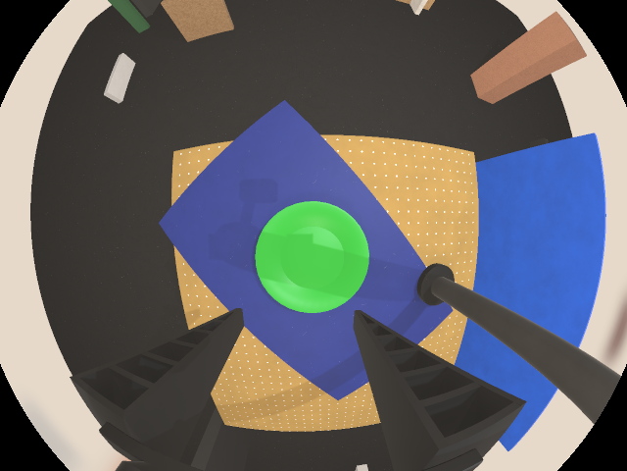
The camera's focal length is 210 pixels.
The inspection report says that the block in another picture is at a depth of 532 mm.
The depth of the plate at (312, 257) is 375 mm.
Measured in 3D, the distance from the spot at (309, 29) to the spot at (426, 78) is 989 mm.
